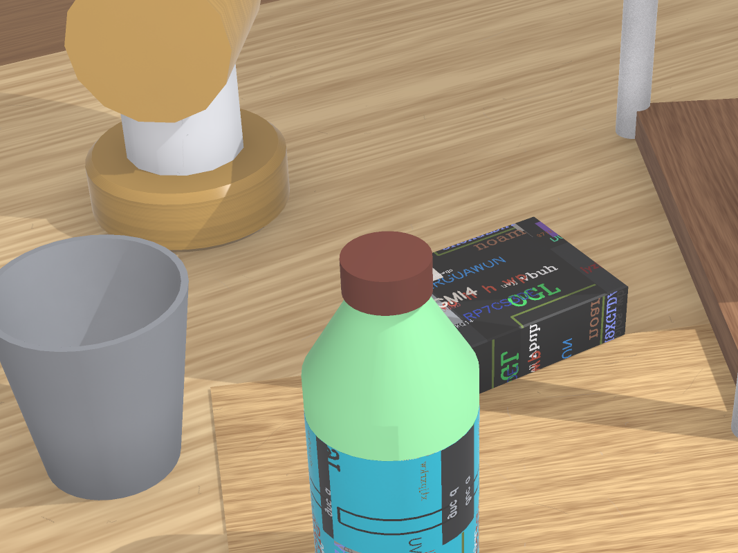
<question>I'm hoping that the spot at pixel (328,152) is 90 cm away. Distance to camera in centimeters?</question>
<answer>84.4 cm</answer>
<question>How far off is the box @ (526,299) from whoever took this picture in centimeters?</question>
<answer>66.2 cm</answer>
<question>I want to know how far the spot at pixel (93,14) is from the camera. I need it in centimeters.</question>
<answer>69.8 cm</answer>
